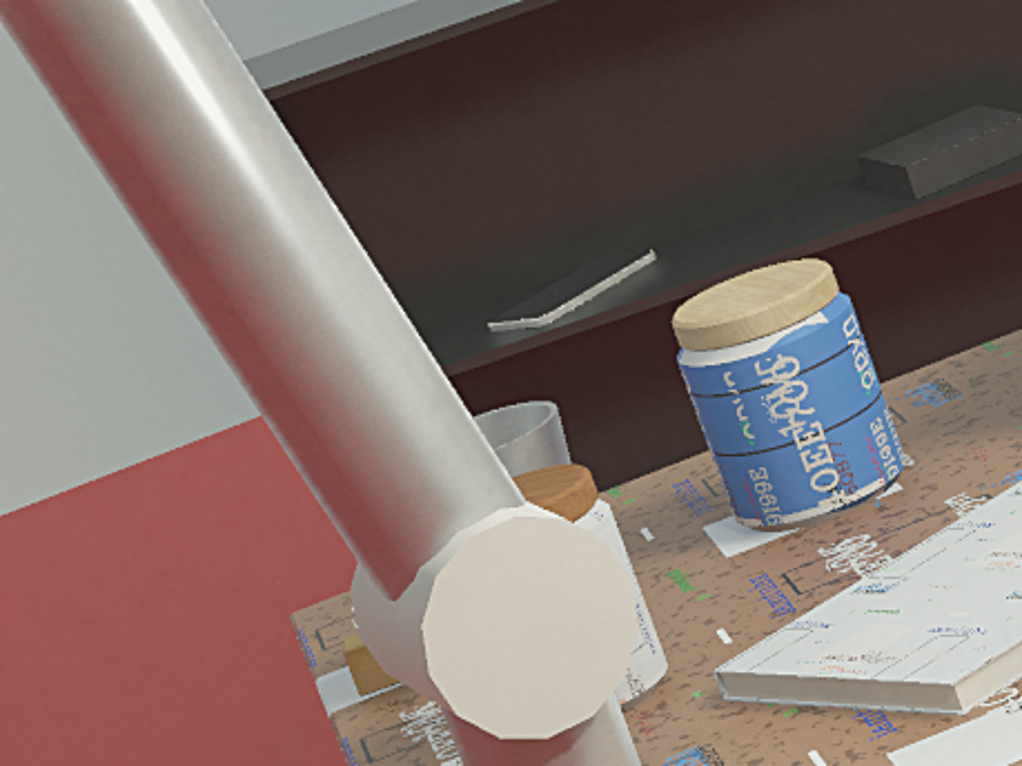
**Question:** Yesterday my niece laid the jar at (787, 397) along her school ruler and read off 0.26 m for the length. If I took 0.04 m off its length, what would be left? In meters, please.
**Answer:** 0.22

